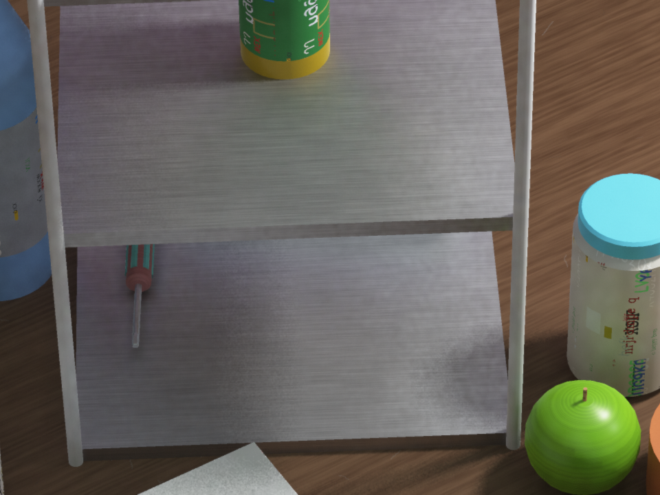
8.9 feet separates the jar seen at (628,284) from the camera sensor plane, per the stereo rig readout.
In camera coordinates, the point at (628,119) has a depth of 10 feet.
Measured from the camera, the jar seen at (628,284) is 8.9 feet away.
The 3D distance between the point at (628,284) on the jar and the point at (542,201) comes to 0.9 feet.
